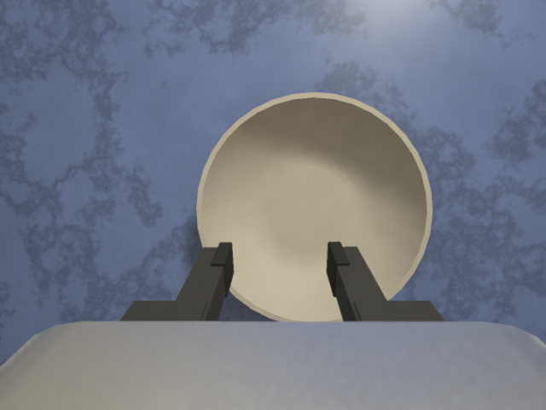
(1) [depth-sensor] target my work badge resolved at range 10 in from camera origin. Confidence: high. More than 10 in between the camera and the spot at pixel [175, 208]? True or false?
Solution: false
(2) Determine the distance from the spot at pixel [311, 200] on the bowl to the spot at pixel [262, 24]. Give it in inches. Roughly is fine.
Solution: 5 in
